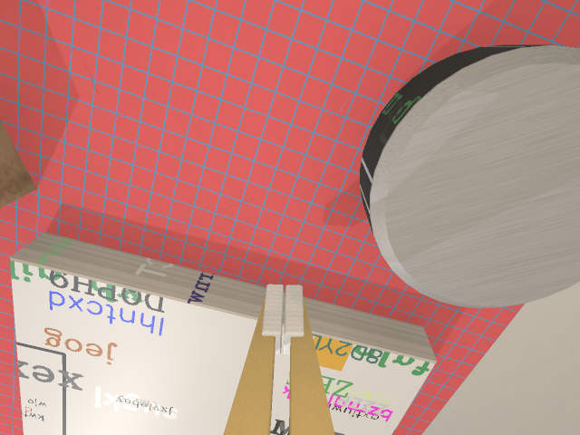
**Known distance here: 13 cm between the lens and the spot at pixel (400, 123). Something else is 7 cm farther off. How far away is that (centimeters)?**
20 cm

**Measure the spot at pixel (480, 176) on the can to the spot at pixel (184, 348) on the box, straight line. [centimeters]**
About 16.3 cm

